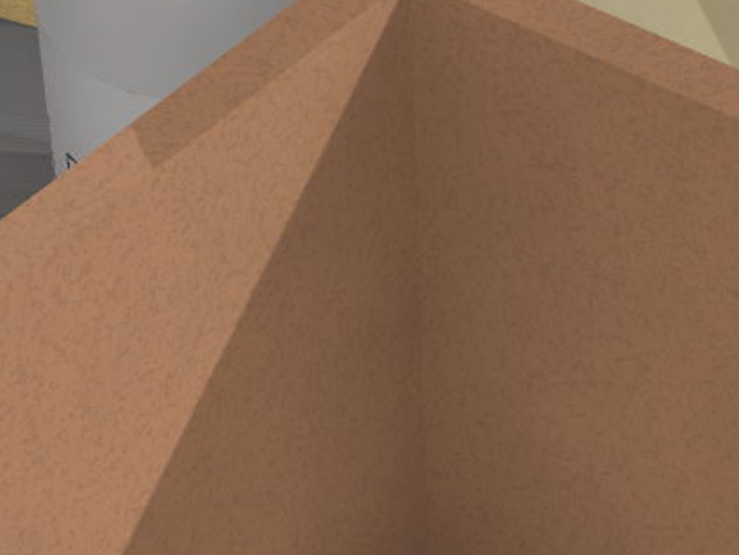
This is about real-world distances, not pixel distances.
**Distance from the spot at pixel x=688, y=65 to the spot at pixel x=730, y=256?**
0.027 m

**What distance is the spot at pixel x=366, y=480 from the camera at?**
0.558 m

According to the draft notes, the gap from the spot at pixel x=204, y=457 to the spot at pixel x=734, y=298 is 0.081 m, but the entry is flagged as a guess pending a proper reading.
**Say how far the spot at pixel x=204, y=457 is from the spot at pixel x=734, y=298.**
0.077 m

